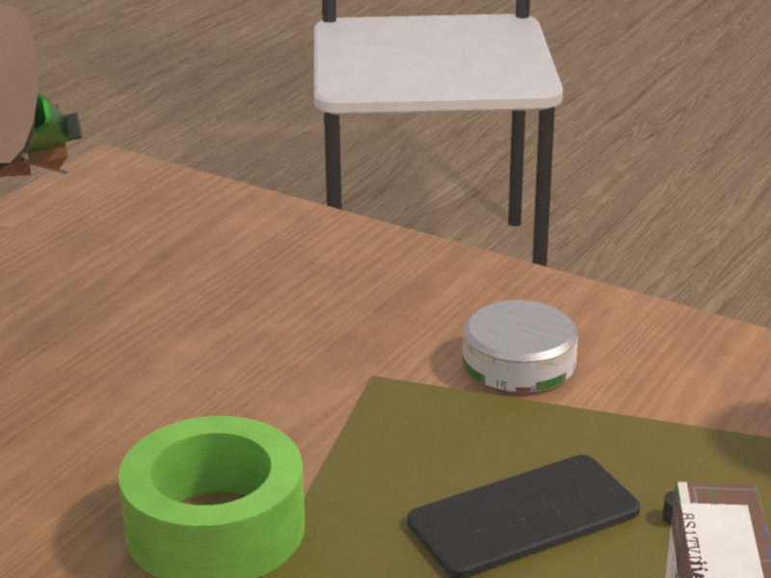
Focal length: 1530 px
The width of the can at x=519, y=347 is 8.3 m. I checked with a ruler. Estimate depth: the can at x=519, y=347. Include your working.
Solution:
8.3 m can't be right, so I'll go by the picture.
True size ≈ 8.3 cm
Edge pixels: (462, 343), (576, 350)
Size in pixels = √((576 − 462)² + (350 − 343)²) = 114 px
Distance = focal length × true size ÷ size in pixels = 1530 × 8.3 ÷ 114 = 111.4 cm
